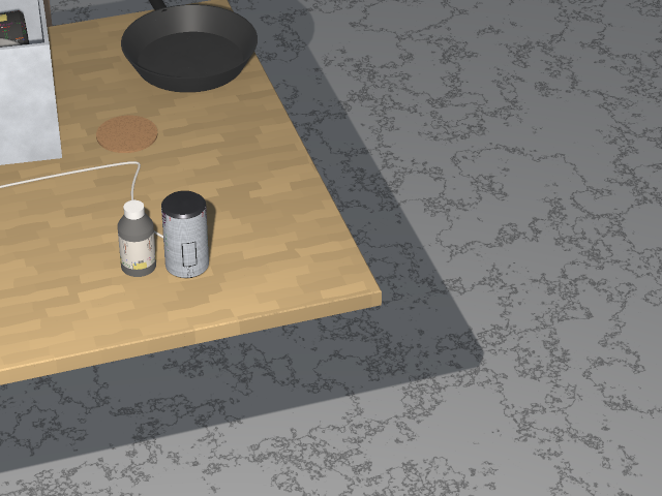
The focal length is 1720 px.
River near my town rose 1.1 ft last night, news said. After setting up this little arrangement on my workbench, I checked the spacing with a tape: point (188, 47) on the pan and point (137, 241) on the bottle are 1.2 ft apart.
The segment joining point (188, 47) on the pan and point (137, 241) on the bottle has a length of 1.2 ft.
